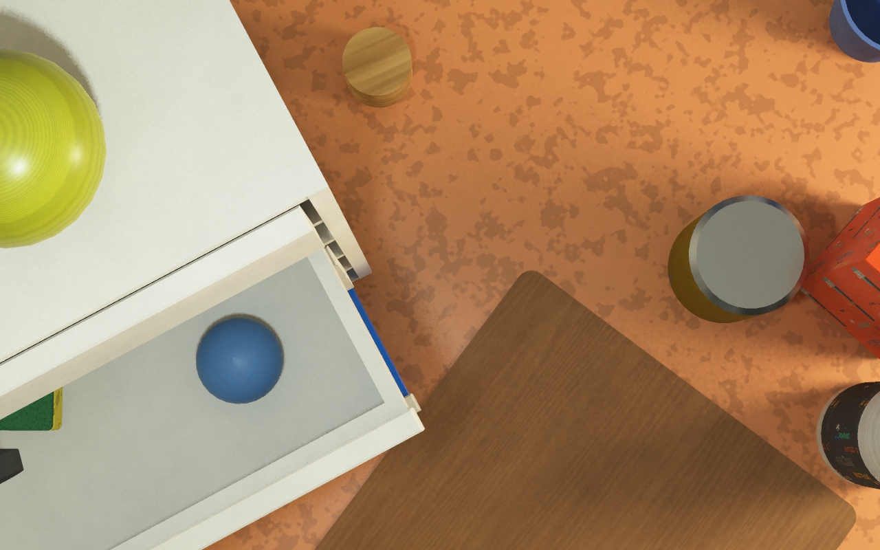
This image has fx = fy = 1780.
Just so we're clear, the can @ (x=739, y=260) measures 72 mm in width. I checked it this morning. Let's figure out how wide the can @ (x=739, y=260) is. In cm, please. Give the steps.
Actual size = 7.2 cm (your figure)
Answer: 7.2 cm
